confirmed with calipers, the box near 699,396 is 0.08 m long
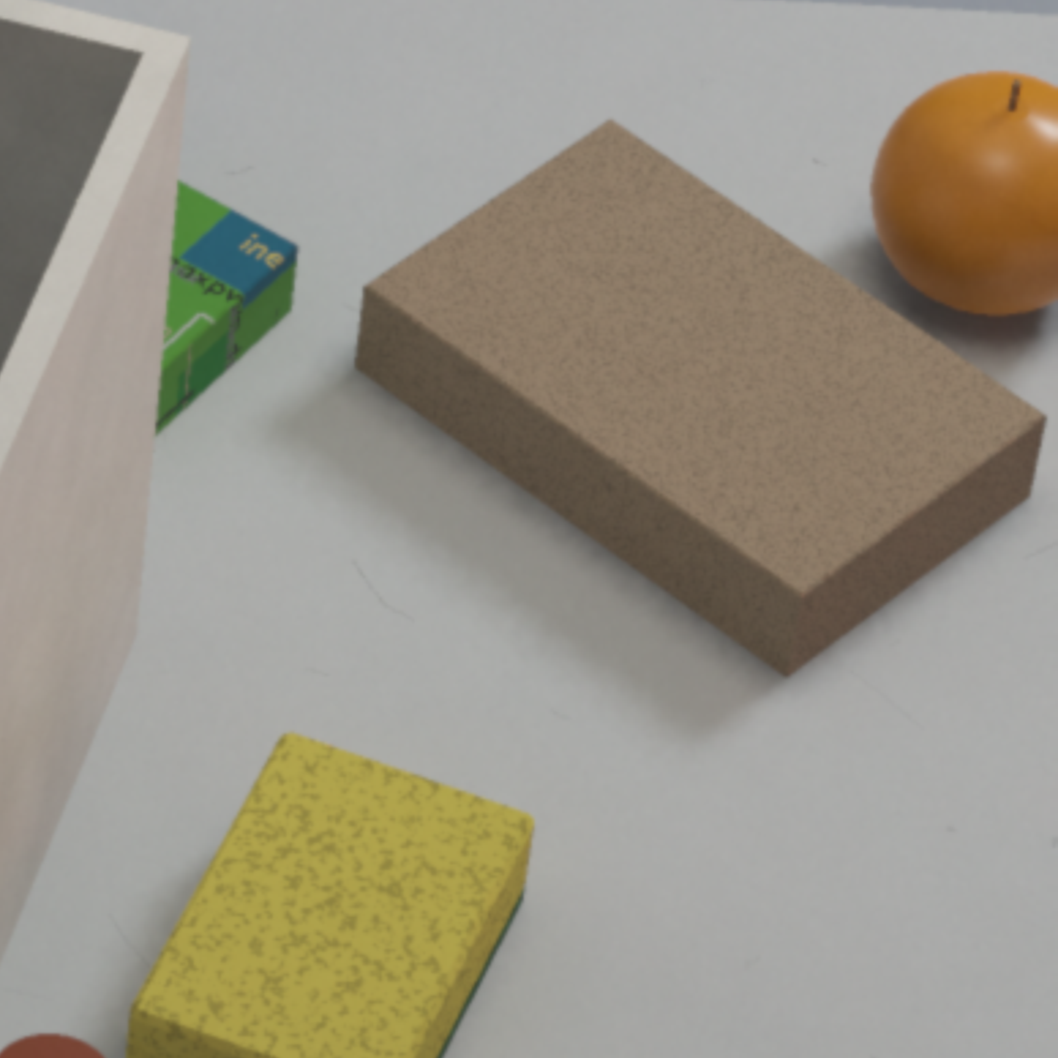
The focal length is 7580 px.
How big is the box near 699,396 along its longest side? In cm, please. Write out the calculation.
Physical span ≈ 8.0 cm (as stated)
Answer: 8.0 cm
